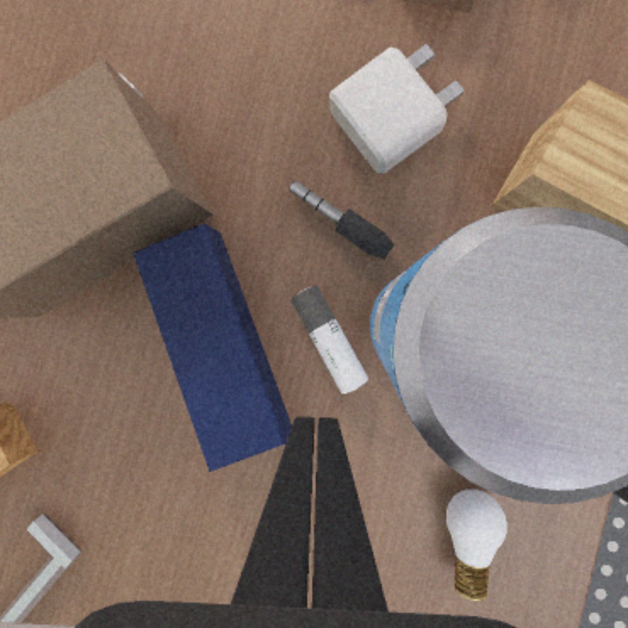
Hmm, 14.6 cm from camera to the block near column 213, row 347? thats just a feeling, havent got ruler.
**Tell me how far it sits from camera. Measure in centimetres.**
19.2 cm

